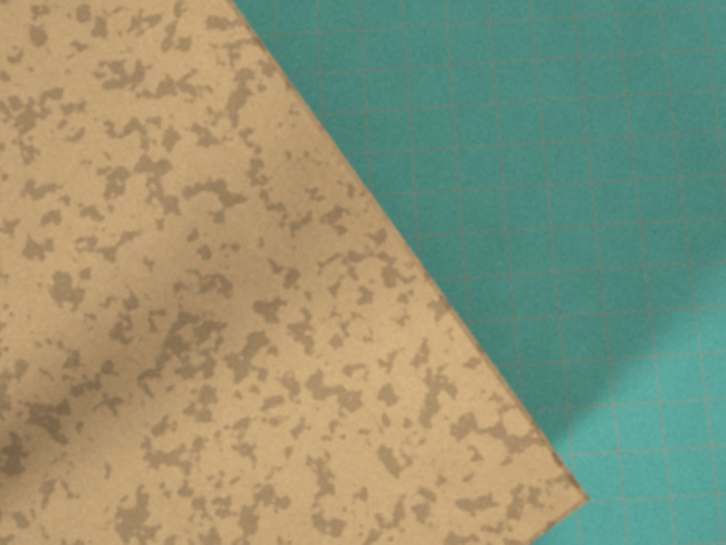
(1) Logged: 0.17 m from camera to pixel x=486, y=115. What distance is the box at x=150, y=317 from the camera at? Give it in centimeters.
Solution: roughly 11.4 cm
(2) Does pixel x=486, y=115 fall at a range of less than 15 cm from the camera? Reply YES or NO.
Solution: NO
